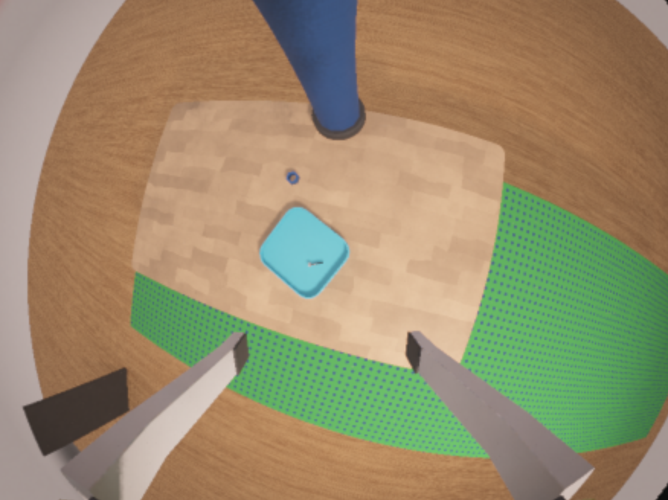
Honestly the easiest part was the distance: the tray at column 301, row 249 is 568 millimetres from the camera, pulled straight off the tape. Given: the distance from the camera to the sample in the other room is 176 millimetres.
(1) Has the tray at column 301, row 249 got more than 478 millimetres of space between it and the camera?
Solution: Yep.
